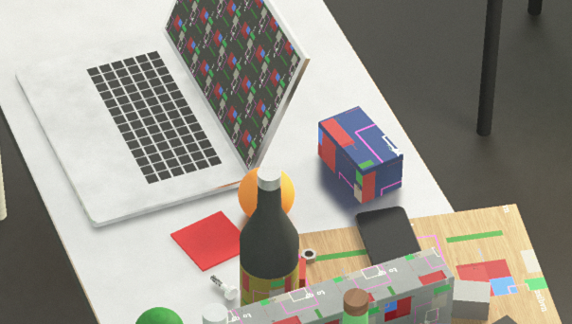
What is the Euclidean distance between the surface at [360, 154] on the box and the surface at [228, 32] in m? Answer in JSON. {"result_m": 0.28}
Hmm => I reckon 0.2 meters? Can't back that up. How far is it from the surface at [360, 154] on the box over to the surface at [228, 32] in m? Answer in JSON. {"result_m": 0.28}
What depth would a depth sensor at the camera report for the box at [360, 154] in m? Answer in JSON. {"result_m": 3.31}
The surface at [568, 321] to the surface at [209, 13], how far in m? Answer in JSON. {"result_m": 1.06}
